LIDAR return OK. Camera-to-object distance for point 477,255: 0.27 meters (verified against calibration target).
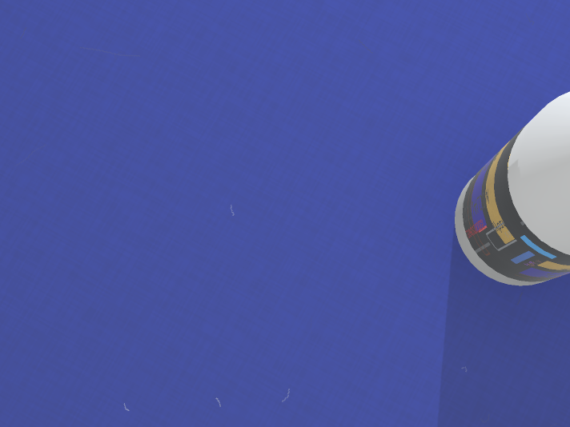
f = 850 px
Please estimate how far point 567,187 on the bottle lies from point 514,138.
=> Approximately 0.032 meters.
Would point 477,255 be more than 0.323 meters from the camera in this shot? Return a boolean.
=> False
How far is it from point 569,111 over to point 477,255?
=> Approximately 0.077 meters.
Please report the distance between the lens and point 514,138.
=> Approximately 0.227 meters.
